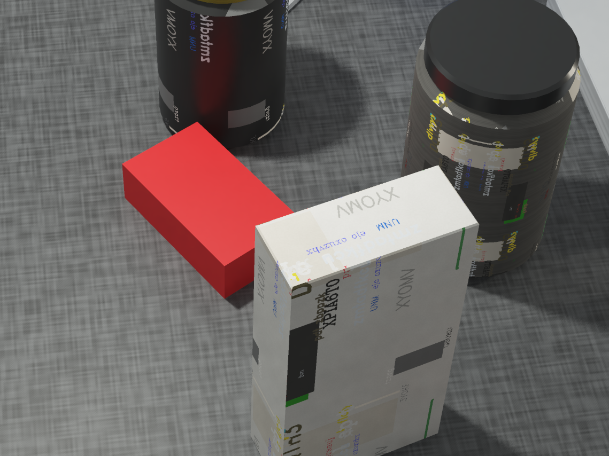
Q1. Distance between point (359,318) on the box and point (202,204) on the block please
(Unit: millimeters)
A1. 205

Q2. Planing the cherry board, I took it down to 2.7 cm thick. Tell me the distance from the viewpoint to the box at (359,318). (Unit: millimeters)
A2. 704

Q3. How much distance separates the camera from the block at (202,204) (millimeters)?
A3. 883

